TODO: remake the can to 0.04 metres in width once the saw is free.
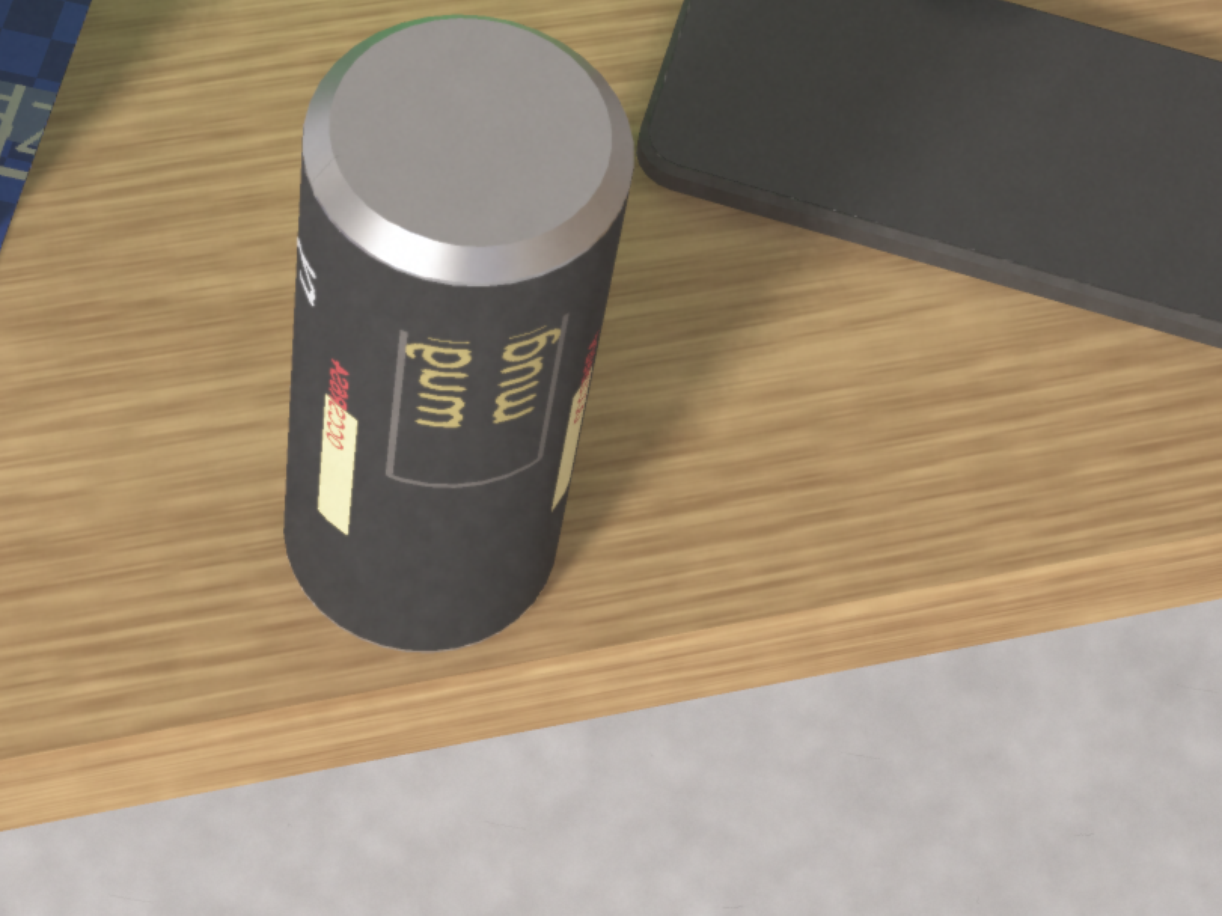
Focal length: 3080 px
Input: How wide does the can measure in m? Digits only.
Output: 0.05
